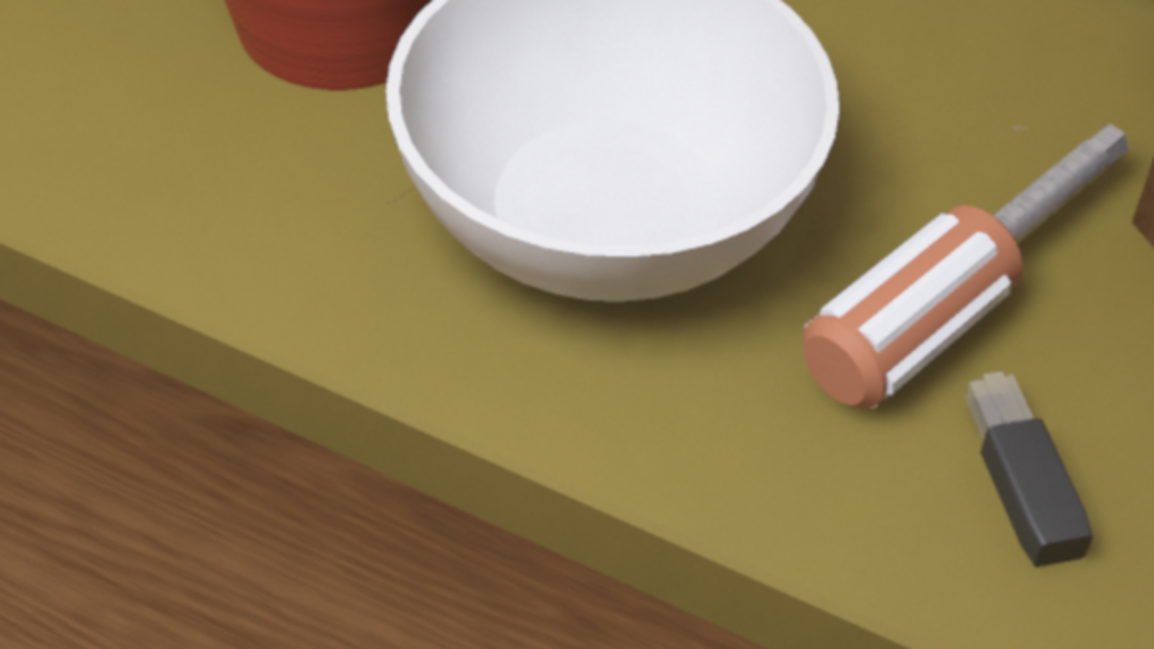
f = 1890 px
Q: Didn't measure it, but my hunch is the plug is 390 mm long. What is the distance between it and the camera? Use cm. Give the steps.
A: Physical span ~ 5.0 cm
Opposite edges: (984, 374), (1067, 560)
Span in the image = sqrt((1067 - 984)**2 + (560 - 374)**2) = 204 px
Distance from the camera = focal length * physical span / span in the image = 1890 * 5.0 / 204 = 46.3 cm
